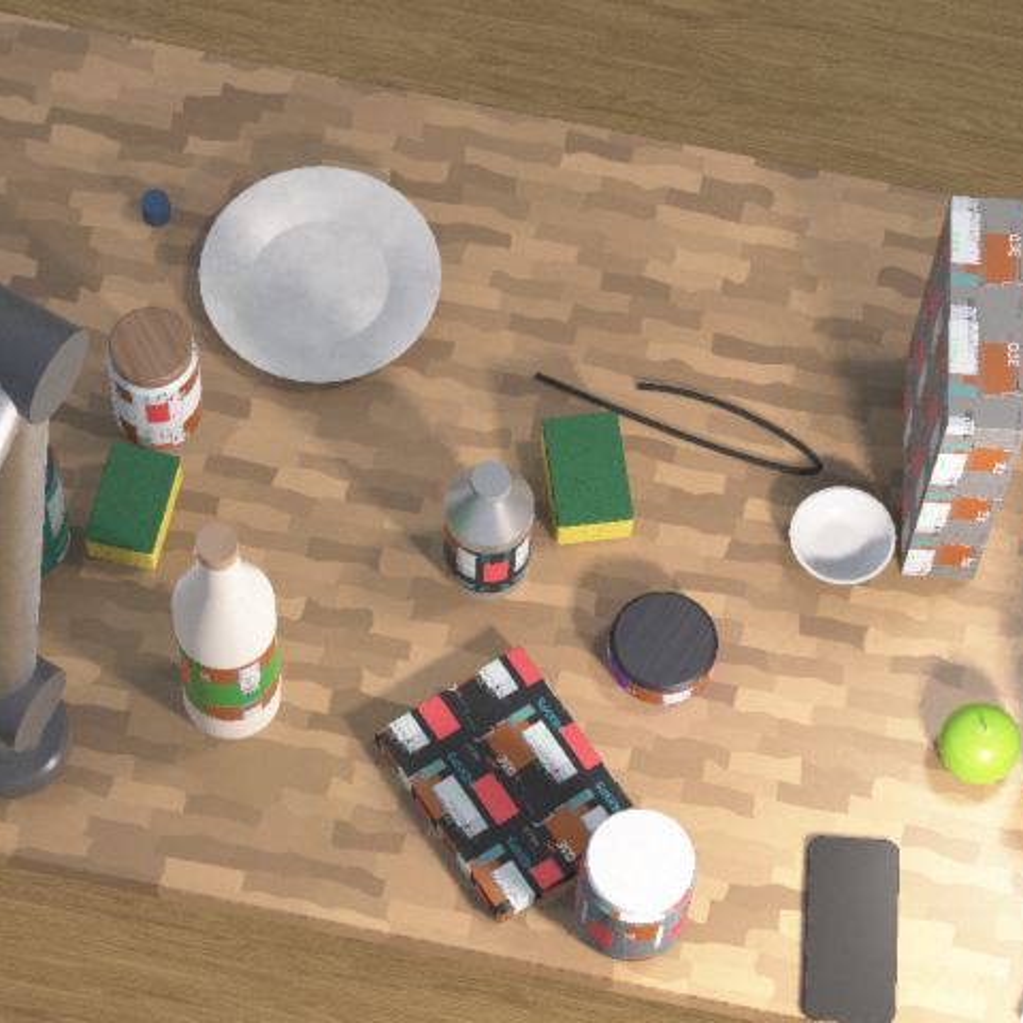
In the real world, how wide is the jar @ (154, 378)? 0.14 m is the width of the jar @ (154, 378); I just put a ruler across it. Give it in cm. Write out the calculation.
Real size = 14.0 cm, as given
So the width is 14.0 cm.
